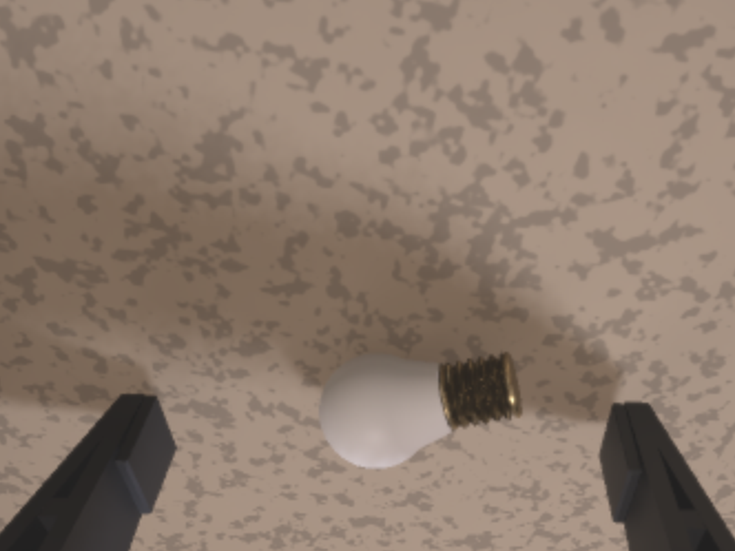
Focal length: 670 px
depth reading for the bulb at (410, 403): 11 centimetres
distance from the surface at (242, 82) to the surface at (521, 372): 7 centimetres
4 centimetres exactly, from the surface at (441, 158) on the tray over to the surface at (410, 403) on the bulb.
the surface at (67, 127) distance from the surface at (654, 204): 9 centimetres
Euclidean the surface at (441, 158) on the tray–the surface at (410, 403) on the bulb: 4 centimetres
